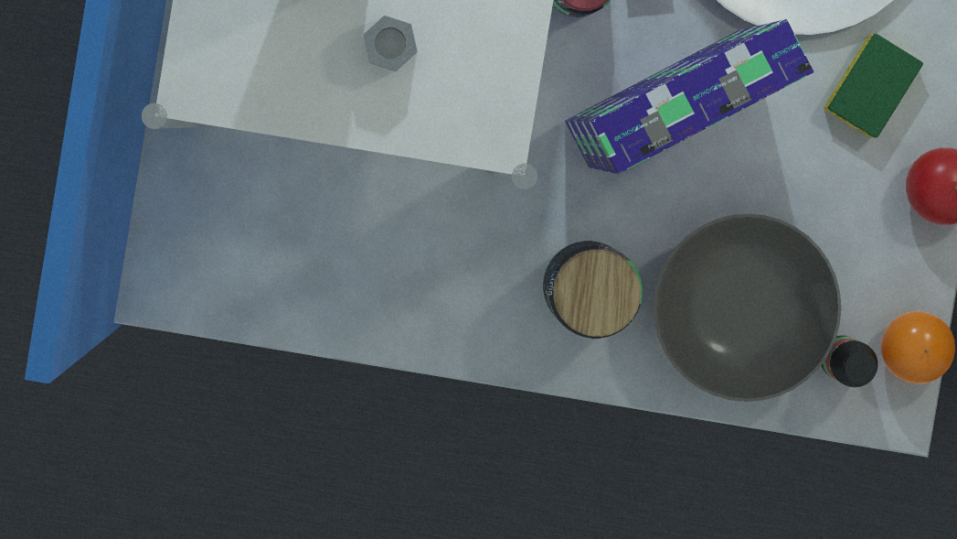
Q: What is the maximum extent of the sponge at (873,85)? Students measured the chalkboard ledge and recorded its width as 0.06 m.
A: 0.09 m
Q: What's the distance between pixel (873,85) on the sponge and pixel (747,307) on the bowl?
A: 0.25 m
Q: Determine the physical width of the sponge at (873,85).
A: 0.06 m
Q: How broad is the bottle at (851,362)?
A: 0.05 m
